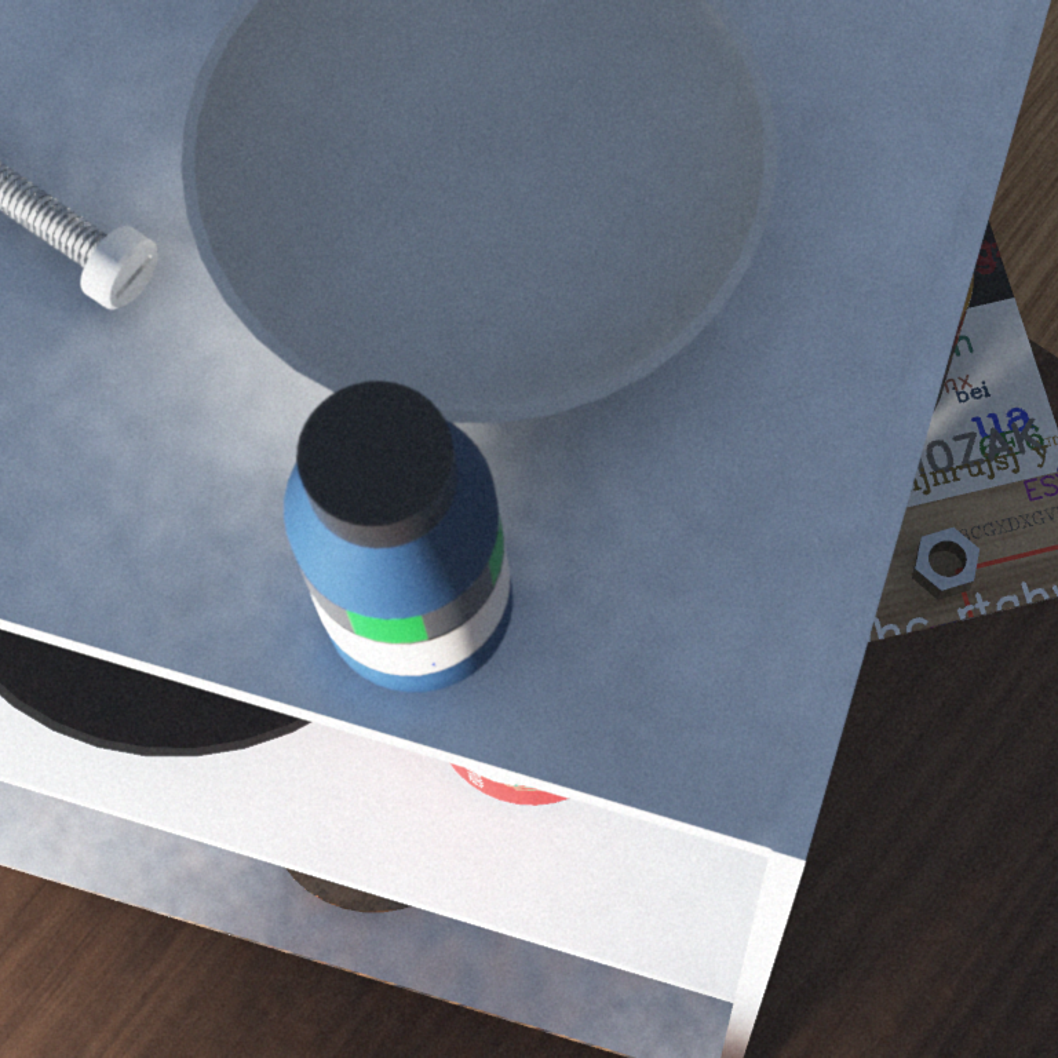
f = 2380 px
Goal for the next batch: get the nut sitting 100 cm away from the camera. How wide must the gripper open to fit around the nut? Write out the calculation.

Distance from the camera ≈ 102.9 cm
Edge pixels: (916, 557), (974, 569)
Apparent span = √((974 − 916)² + (569 − 557)²) = 59 px
Actual span = distance from the camera × apparent span / focal length = 102.9 × 59 / 2380 = 2.6 cm
